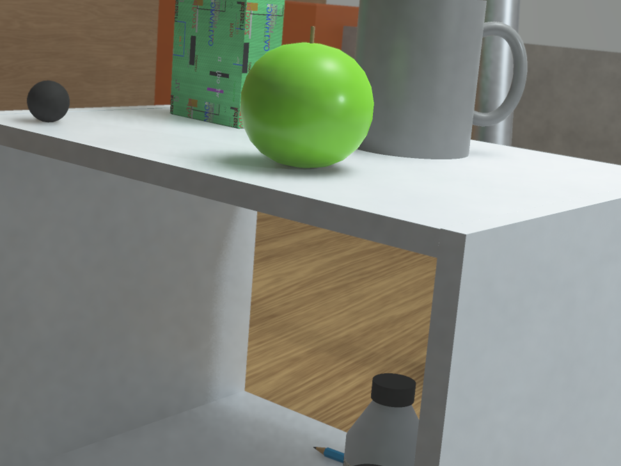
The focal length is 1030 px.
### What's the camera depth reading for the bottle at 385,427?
about 693 millimeters

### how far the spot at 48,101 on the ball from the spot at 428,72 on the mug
about 266 millimeters

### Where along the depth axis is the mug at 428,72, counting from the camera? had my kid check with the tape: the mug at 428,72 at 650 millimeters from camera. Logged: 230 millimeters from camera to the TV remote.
650 millimeters

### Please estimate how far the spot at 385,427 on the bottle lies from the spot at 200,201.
about 308 millimeters

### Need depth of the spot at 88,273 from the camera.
about 794 millimeters

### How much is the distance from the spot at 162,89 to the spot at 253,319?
about 1238 millimeters

